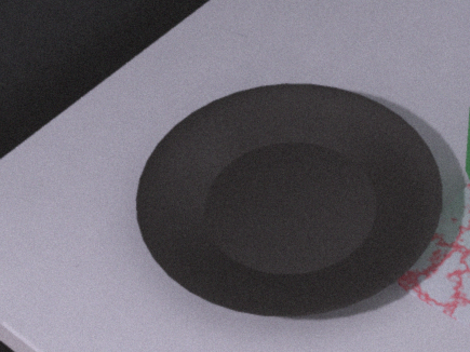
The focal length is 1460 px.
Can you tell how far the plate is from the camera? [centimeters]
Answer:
93.5
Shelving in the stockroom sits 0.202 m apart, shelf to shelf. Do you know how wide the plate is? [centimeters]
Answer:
19.2
